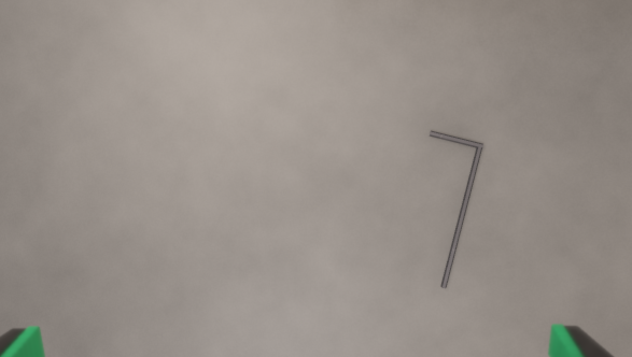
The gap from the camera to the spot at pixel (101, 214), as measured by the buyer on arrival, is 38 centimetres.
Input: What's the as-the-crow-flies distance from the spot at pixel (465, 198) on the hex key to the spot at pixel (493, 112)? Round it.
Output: 5 centimetres
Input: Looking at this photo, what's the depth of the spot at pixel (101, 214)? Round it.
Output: 38 centimetres
